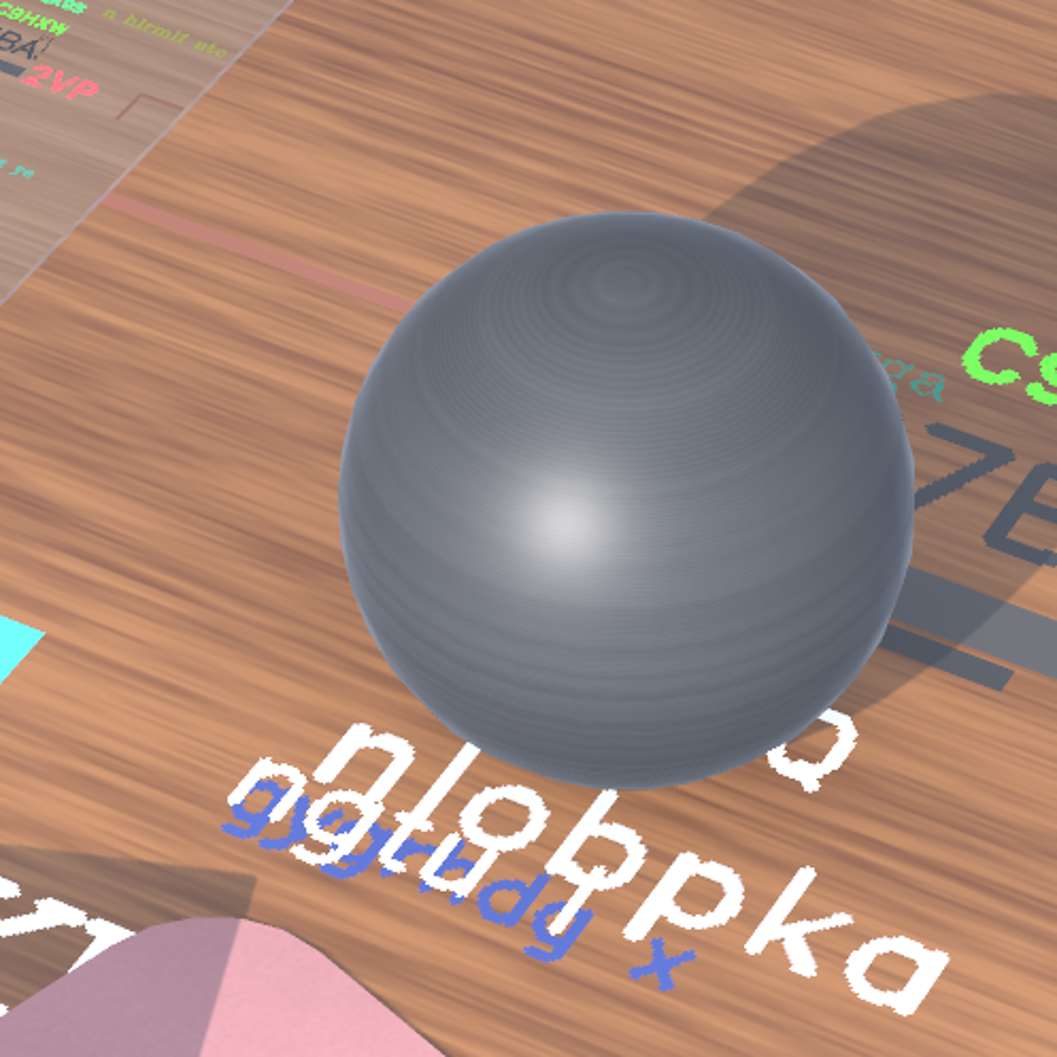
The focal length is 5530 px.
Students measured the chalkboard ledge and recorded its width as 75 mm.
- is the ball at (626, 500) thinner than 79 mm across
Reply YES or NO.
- YES
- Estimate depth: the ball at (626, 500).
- 515 mm
